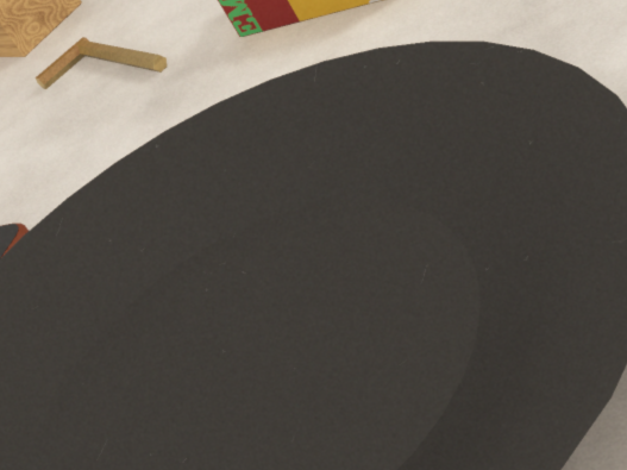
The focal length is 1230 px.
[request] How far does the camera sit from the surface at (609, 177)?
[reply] 28.2 cm
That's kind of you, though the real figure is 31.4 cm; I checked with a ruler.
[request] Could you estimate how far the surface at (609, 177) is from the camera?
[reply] 31.4 cm
